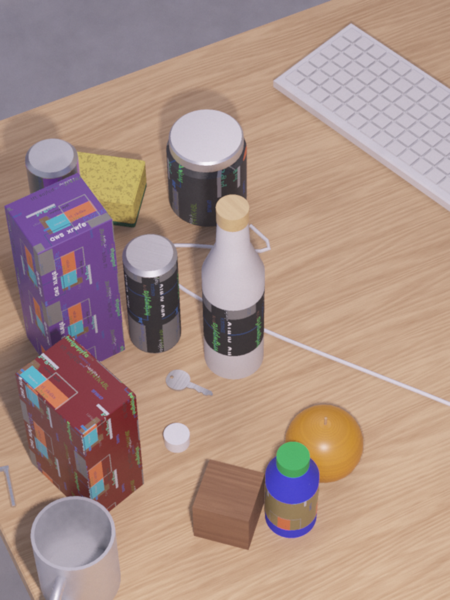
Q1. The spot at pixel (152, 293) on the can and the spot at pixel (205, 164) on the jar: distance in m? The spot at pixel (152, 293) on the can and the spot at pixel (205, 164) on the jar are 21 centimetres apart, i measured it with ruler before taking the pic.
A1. 0.21 m.

